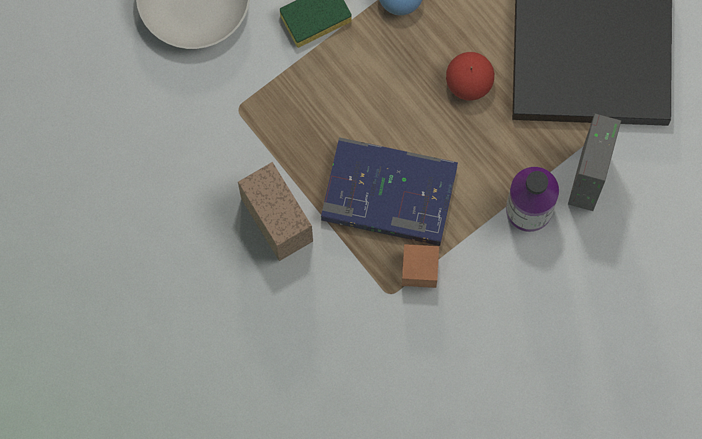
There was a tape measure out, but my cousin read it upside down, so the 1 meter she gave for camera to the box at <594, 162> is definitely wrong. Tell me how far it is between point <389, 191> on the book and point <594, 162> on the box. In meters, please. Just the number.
0.31

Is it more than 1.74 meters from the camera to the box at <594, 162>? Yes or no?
yes

